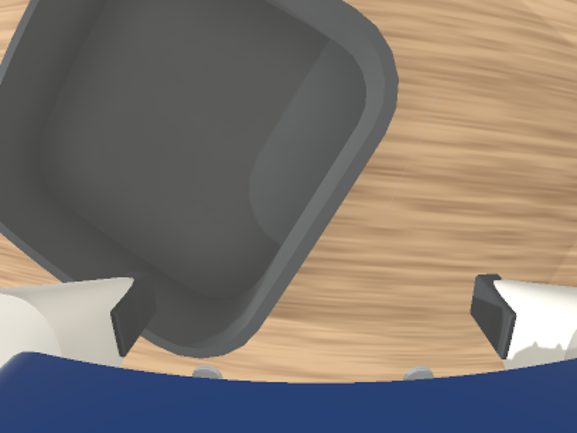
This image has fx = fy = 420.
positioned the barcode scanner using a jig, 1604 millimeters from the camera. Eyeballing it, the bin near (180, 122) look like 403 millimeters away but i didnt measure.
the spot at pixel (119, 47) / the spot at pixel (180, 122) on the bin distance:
69 millimeters.
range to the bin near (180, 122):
259 millimeters.
